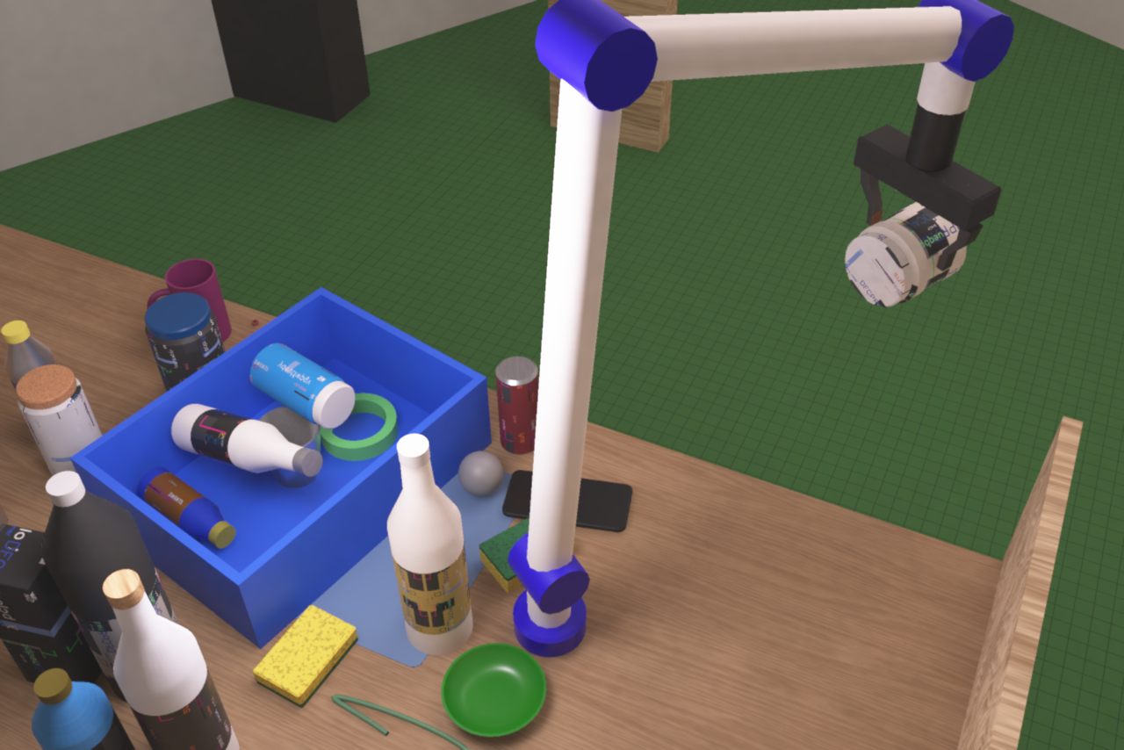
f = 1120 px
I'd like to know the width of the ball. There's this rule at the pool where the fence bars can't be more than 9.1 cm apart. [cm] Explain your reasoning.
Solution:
Distance from the camera ~ 138.4 cm
Edges: (458, 473), (502, 473)
Size in the image = 502 - 458 = 44 px
Actual size = distance from the camera * size in the image / focal length = 138.4 * 44 / 1120 = 5.4 cm
